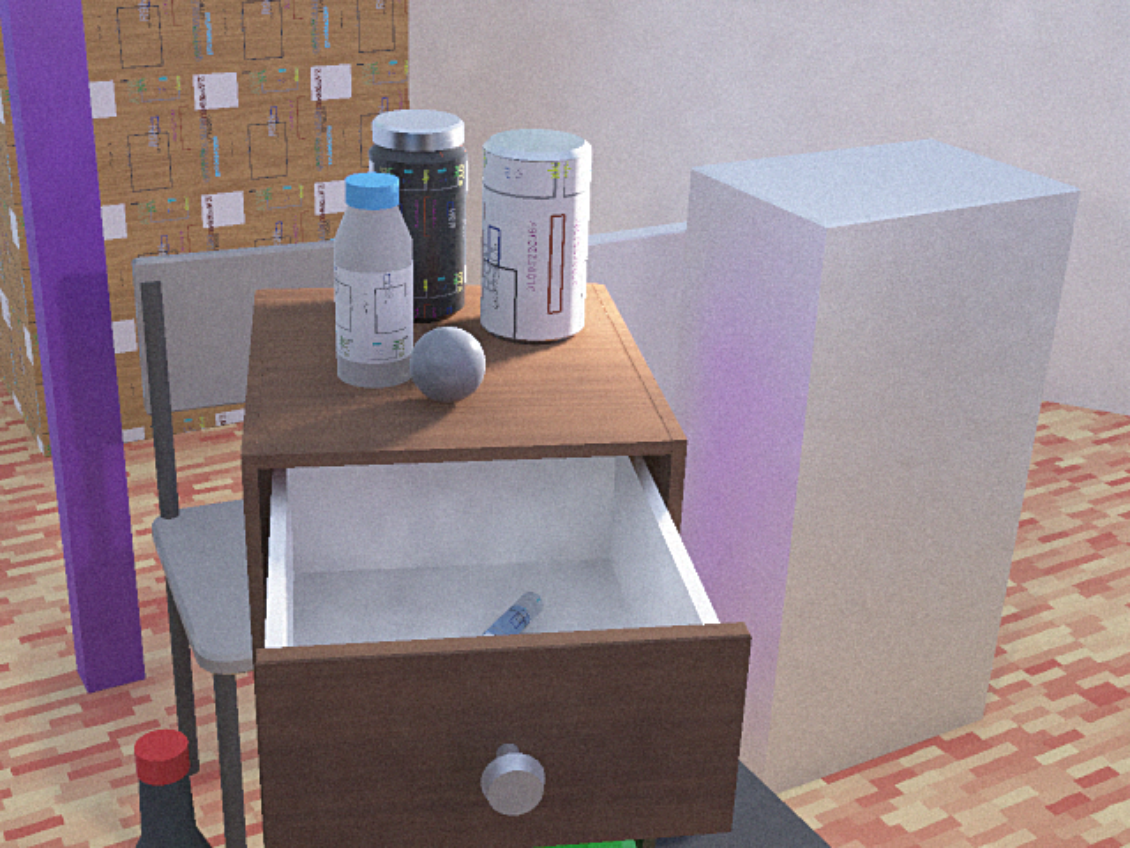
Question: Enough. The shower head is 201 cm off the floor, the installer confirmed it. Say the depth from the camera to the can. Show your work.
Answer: Physical size ≈ 13.1 cm
Edges: (534, 343), (537, 130)
Apparent size = √((537 - 534)² + (343 - 130)²) = 213 px
Focal length ≈ 1490 px
Distance from the camera = focal length × physical size / apparent size = 1490 × 13.1 / 213 = 91.6 cm
